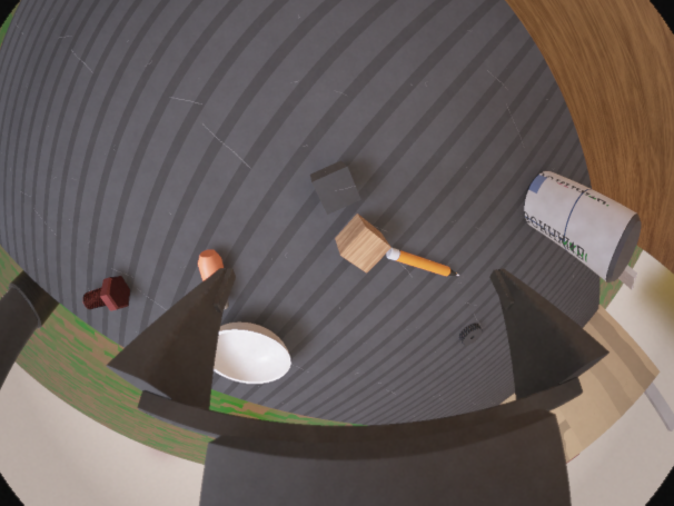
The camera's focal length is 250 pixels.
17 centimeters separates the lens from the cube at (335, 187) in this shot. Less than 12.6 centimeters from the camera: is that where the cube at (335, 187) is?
no
